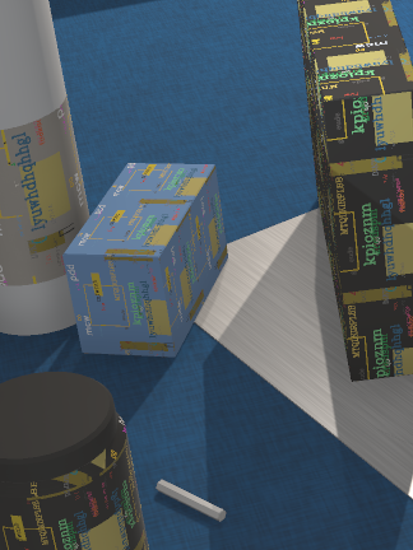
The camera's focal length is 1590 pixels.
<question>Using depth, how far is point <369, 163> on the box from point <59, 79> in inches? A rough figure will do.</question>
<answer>~9 in</answer>
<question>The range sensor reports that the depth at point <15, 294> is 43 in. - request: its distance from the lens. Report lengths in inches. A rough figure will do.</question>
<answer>43 in</answer>
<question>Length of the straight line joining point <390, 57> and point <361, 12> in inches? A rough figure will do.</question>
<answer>~3 in</answer>
